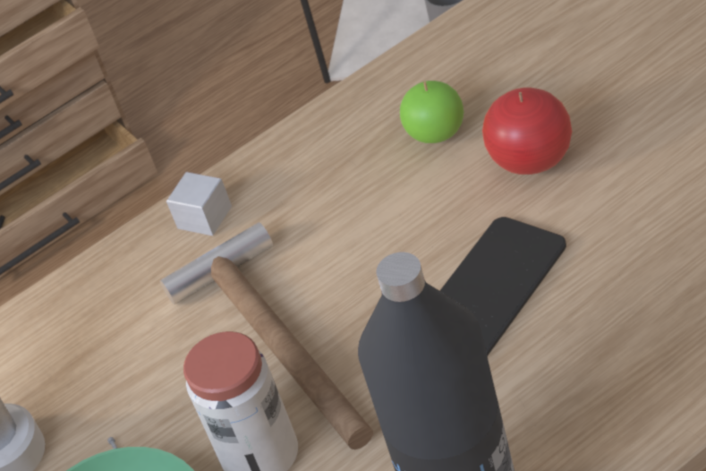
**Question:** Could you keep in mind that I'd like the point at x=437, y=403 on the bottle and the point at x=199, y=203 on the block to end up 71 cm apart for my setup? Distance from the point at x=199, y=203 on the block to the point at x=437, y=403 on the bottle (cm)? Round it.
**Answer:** 52

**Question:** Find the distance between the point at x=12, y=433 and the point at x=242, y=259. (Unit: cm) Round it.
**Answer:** 28

